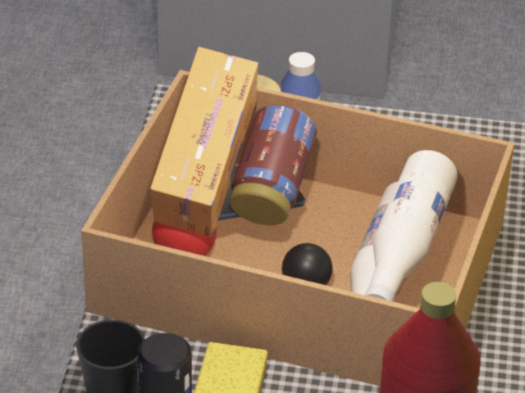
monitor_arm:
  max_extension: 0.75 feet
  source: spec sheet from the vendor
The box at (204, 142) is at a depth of 6 feet.
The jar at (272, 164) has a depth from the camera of 7 feet.
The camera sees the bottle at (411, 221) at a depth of 6 feet.
